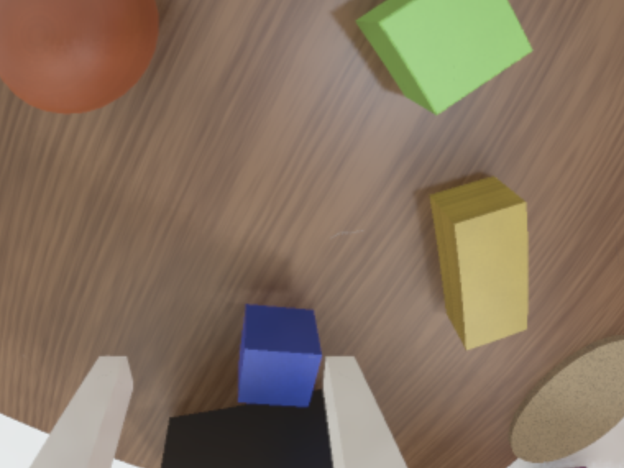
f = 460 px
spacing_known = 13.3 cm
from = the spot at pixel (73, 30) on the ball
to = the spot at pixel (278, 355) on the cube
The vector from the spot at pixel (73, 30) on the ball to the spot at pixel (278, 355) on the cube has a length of 13.3 cm.
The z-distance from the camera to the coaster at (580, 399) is 25.4 cm.
